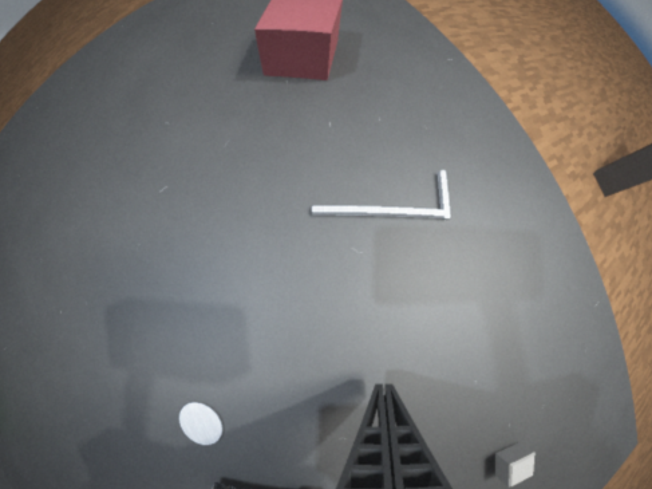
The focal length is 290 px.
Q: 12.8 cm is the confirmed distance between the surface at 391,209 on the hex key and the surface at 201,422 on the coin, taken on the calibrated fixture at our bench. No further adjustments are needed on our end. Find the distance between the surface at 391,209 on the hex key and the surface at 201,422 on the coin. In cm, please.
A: 12.8 cm.
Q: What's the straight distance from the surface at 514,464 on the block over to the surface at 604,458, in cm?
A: 12.5 cm.
